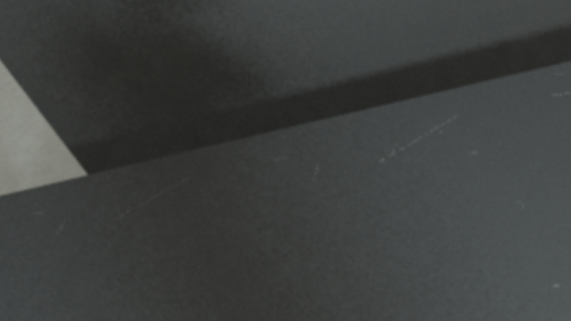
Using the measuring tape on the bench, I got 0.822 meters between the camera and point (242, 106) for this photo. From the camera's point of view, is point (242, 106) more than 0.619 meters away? yes
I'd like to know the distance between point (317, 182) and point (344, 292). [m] 0.117 meters
